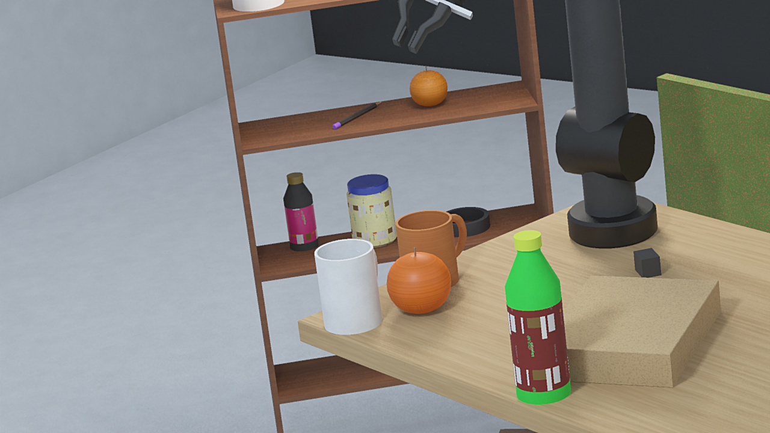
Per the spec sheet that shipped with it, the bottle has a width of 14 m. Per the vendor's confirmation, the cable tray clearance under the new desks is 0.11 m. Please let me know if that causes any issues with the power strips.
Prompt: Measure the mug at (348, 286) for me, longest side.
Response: Probably 0.12 m.

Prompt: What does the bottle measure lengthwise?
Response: Roughly 0.2 m at its longest.

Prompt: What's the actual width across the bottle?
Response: That 14 m doesn't fit this picture. I'd estimate 0.06 m.

